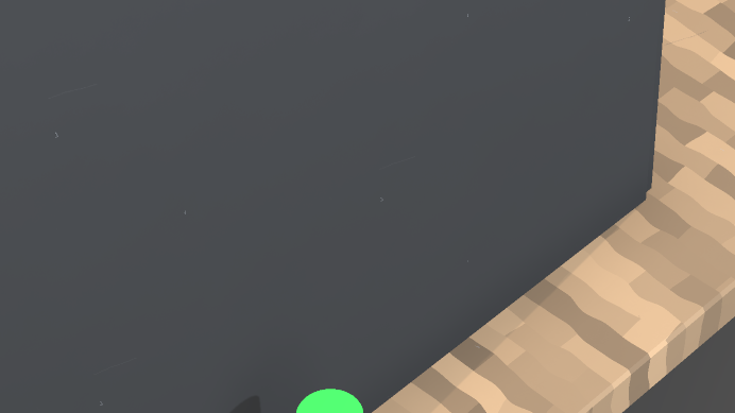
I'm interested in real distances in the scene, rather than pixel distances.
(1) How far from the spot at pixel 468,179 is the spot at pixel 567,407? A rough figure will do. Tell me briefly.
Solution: 13 cm or so.
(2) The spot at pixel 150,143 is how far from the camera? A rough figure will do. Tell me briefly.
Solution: Depth: 106 cm.
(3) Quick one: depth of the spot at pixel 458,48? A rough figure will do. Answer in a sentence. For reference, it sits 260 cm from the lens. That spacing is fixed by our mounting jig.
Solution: The camera is 260 cm from the spot at pixel 458,48.
